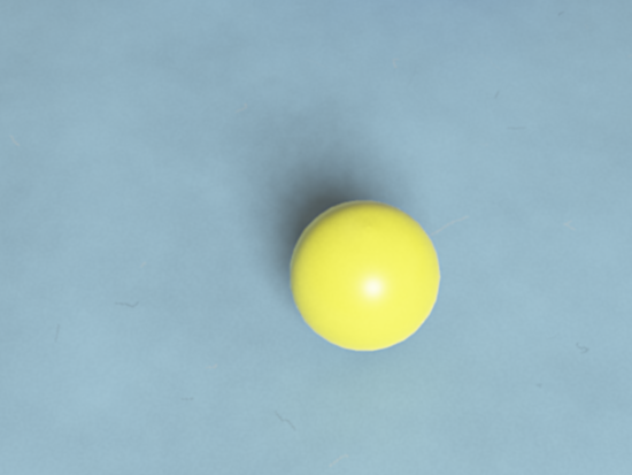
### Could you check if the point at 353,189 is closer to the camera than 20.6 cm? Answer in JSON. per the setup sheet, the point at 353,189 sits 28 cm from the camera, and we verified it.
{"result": false}

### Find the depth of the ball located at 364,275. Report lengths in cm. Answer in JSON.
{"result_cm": 22.5}

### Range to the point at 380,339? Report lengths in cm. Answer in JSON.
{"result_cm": 23.2}

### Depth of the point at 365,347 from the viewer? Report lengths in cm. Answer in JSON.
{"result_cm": 23.6}

